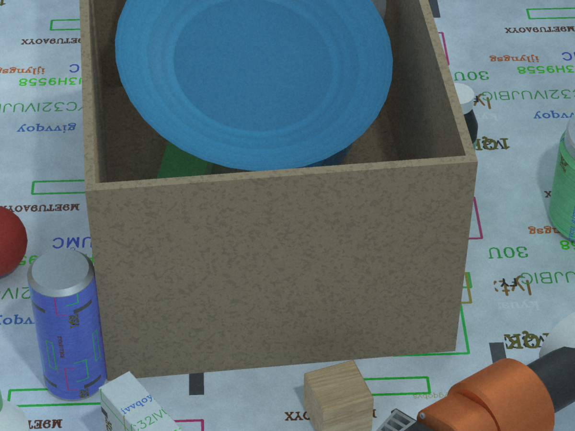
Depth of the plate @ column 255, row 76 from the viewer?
Somewhere near 131.7 centimetres.
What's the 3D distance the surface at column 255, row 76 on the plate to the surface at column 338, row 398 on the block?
The distance is about 29 centimetres.
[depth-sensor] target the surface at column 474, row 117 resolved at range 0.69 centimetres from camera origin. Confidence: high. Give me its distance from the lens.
0.69 centimetres can't be right. It looks like about 140.1 centimetres.
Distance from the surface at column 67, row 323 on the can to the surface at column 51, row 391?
9.5 centimetres
